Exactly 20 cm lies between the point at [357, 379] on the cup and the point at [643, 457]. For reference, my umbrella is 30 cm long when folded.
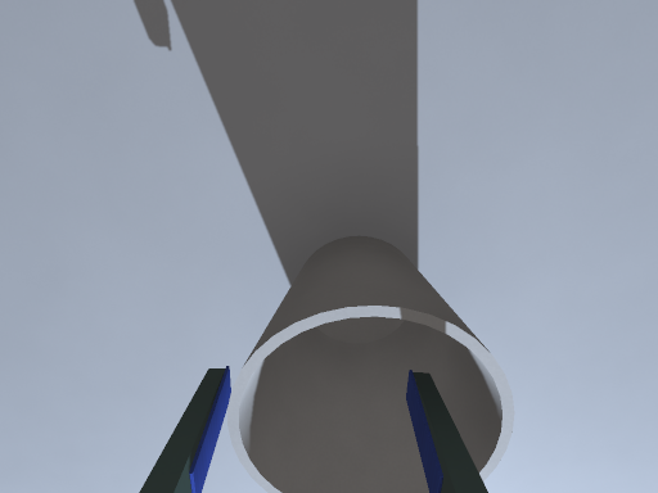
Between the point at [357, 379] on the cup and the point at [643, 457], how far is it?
20 cm
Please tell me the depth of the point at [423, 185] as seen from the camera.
19.7 cm
